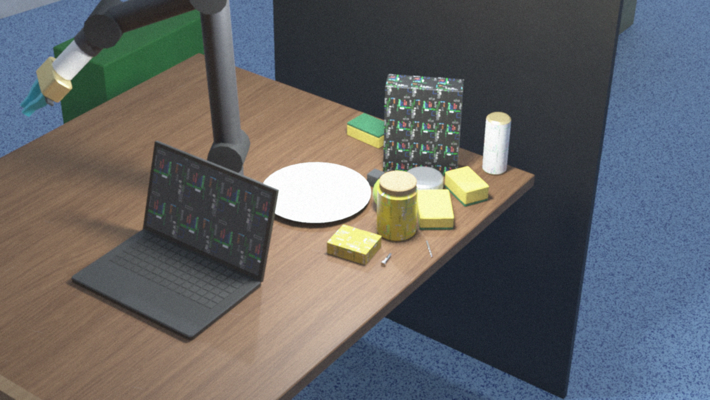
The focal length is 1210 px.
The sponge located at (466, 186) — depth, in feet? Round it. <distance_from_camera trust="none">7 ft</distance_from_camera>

approx. 8 ft

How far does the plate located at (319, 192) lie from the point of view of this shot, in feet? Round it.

approx. 9 ft

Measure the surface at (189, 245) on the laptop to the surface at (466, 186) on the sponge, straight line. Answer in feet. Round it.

approx. 2 ft

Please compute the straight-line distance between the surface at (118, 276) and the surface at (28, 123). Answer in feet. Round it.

approx. 8 ft

